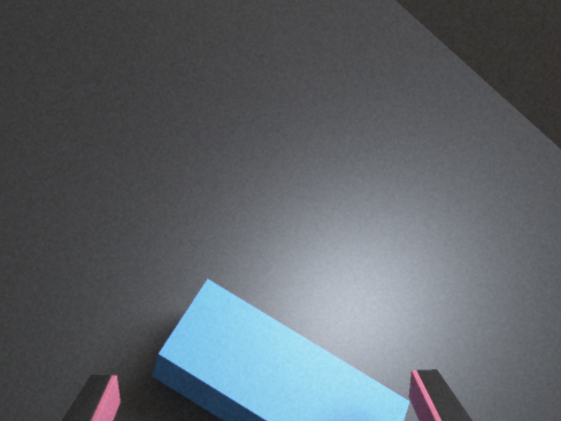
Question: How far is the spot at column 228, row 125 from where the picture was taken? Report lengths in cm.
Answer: 27 cm

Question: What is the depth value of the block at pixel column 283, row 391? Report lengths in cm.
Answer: 16.9 cm

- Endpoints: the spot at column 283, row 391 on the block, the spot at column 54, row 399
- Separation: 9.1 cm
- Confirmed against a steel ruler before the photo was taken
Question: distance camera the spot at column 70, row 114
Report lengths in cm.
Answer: 25.6 cm

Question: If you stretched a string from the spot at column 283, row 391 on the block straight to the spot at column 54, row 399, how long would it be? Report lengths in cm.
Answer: 9.1 cm

